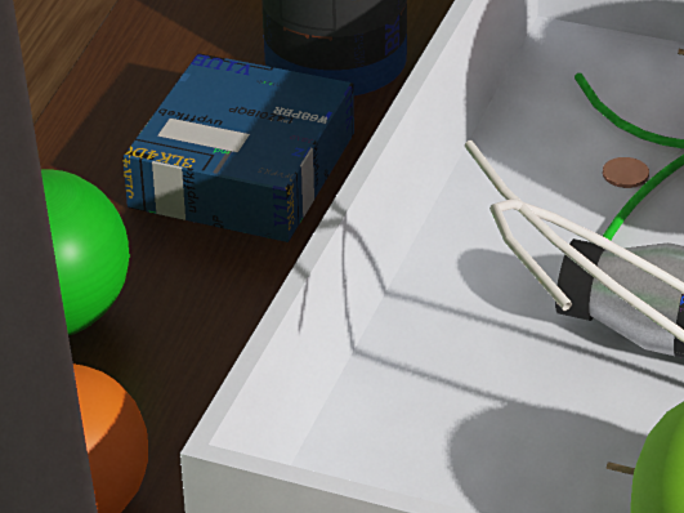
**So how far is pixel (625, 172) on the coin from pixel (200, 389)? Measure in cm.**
21.8 cm or so.

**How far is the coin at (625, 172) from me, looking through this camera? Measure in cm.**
I'd estimate 96.6 cm.

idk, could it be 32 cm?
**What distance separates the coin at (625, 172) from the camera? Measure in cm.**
Around 96.6 cm.

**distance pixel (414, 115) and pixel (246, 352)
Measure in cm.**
I get 16.1 cm.

